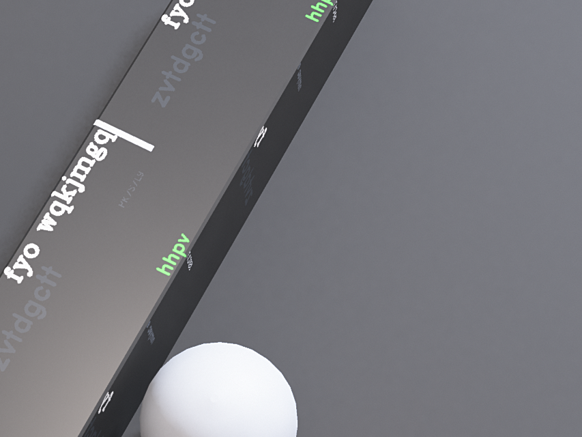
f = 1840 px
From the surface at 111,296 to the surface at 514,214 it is 128 mm.
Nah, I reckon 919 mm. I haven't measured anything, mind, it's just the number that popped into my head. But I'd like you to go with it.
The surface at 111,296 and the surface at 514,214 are 128 mm apart.
